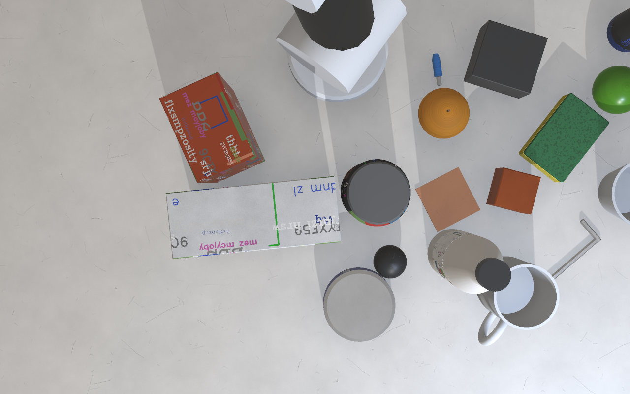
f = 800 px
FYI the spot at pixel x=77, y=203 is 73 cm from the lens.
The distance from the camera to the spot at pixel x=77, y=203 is 73 cm.
